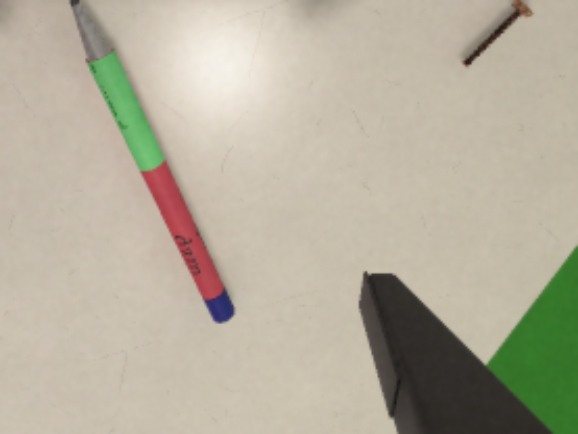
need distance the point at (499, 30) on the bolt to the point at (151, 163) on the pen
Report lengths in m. 0.125m
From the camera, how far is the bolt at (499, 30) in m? 0.204m
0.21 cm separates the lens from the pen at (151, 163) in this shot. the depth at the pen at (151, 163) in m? 0.21 cm can't be right. It looks like about 0.207m.
